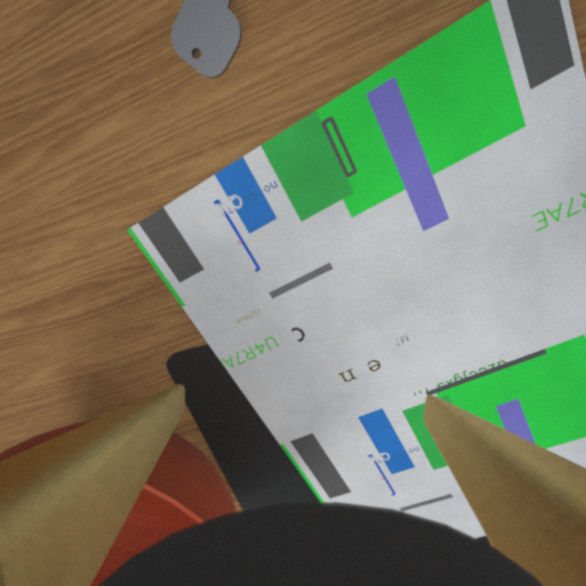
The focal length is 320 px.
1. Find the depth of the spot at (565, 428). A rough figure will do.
About 19 centimeters.
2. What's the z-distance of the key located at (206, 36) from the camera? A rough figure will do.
About 13 centimeters.
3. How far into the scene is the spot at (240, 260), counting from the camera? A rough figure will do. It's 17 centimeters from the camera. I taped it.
17 centimeters.
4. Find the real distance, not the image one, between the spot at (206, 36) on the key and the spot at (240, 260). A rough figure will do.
About 10 centimeters.
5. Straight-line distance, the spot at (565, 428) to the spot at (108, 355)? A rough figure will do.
About 29 centimeters.
